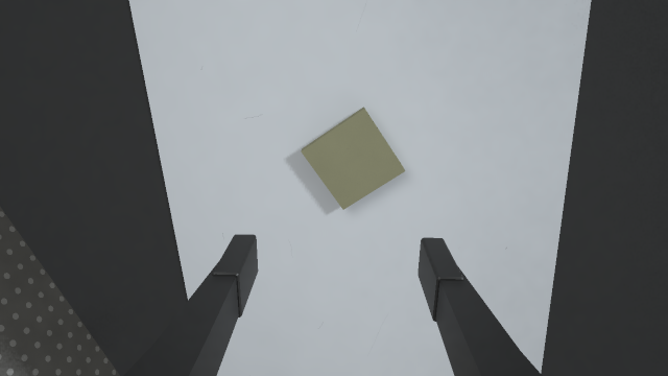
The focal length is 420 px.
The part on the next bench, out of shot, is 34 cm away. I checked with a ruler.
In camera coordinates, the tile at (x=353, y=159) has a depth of 29 cm.
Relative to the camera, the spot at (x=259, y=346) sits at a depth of 35 cm.
